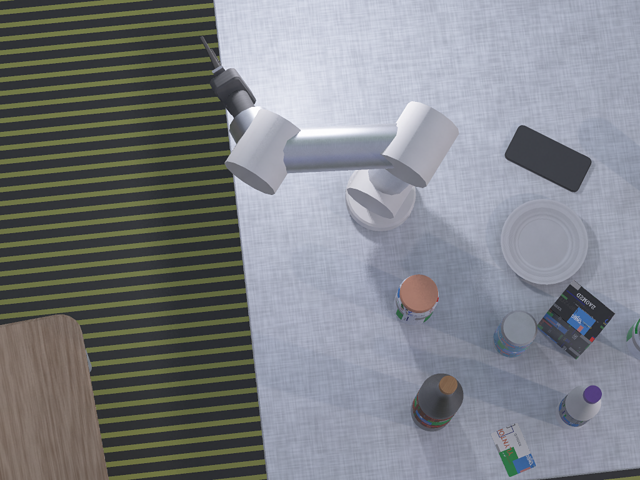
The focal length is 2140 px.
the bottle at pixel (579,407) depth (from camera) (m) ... 3.7
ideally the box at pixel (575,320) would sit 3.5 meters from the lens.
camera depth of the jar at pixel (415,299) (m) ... 3.8
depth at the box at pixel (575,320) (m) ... 3.8
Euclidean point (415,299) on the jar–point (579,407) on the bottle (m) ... 0.3
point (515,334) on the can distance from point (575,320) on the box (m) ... 0.1
